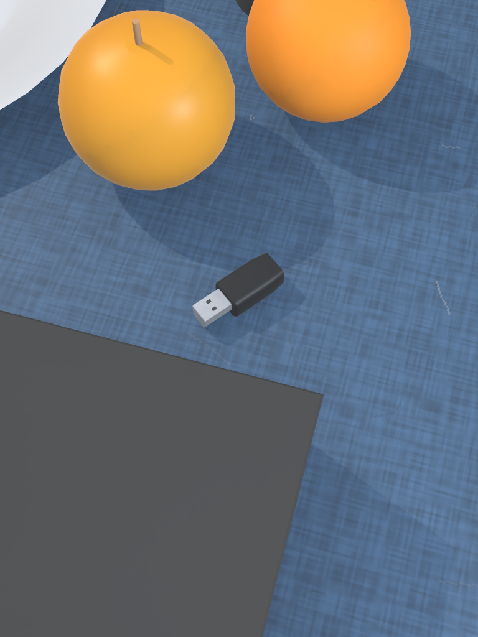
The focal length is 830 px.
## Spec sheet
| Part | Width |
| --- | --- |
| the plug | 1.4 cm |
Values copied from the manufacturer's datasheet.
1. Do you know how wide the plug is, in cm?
1.4 cm, as you mentioned.
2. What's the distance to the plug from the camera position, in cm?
29.3 cm.
